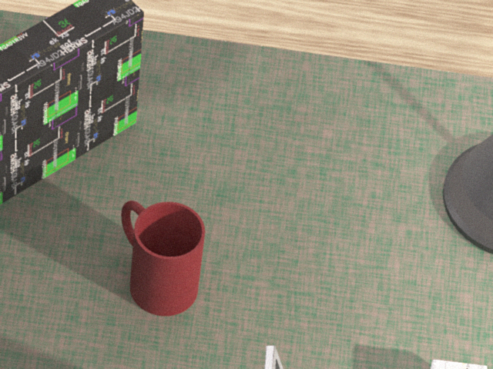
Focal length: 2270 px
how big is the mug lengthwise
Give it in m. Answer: 0.12 m
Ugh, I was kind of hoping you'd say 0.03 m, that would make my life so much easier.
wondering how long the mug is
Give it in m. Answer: 0.12 m
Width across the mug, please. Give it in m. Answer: 0.07 m
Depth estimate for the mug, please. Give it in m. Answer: 2.31 m
